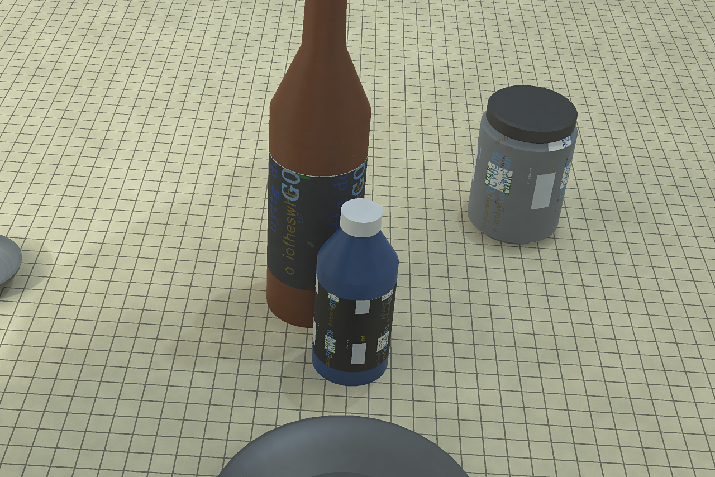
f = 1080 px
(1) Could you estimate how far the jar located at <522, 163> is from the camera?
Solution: 94.1 cm from the camera.
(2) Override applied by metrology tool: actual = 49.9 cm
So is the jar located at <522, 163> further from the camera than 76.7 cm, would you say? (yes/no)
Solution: no
